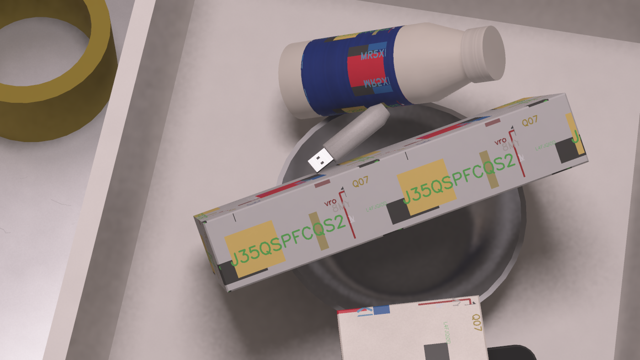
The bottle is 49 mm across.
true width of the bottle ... 49 mm
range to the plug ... 1096 mm
